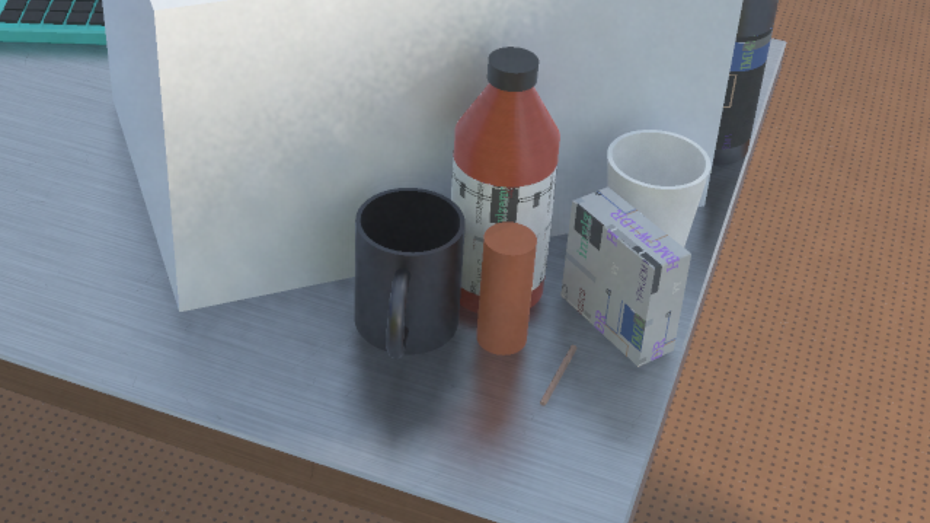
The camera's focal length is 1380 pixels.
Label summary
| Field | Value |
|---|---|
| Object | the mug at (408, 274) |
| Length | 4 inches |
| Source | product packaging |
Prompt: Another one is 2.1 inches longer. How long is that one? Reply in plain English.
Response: Going by the figure you gave, it's 6.1 inches.

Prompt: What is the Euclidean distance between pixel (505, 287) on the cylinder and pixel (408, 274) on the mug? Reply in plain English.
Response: I get 2.4 inches.

